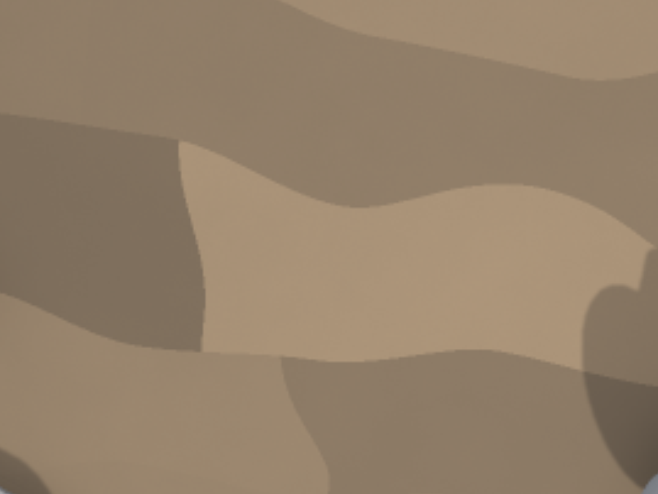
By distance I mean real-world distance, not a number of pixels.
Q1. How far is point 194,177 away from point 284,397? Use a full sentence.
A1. A straight line from point 194,177 to point 284,397 would be 5.6 cm long.

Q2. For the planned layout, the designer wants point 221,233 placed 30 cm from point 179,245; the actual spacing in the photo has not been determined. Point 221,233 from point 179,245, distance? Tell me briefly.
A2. The distance from point 221,233 to point 179,245 is 1 cm.

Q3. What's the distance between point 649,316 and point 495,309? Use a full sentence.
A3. The direct distance between point 649,316 and point 495,309 works out to 3.7 cm.

